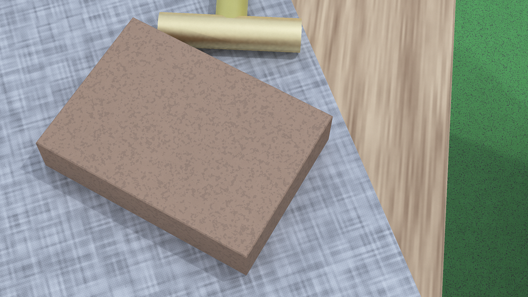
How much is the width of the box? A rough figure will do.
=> 7 inches
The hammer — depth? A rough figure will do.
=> 27 inches
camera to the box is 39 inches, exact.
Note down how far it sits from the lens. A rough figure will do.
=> 39 inches
